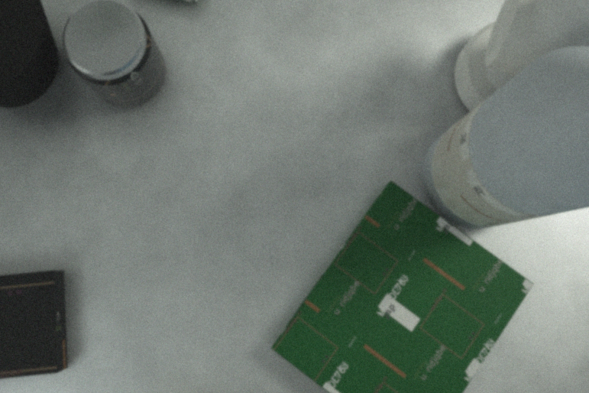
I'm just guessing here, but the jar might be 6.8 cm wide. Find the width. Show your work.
Depth ≈ 55.7 cm
Endpoints: (85, 81), (146, 23)
Size in pixels = √((146 − 85)² + (81 − 23)²) = 84 px
Focal length ≈ 750 px
True size = depth × size in pixels / focal length = 55.7 × 84 / 750 = 6.2 cm
